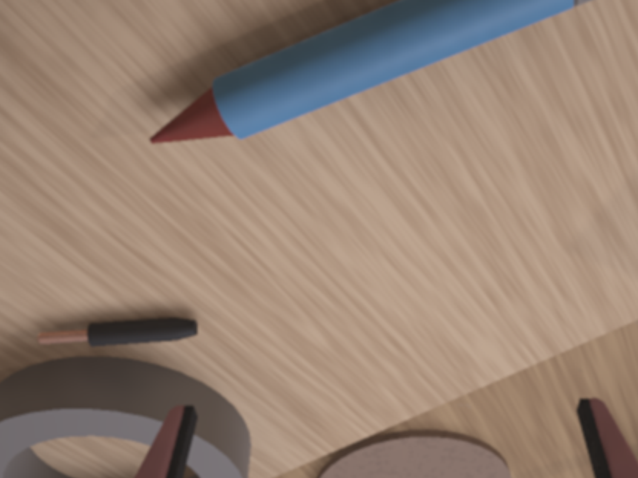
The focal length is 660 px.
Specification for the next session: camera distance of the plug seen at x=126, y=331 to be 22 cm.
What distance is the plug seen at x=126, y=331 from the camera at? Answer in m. The plug seen at x=126, y=331 sits about 0.228 m away.
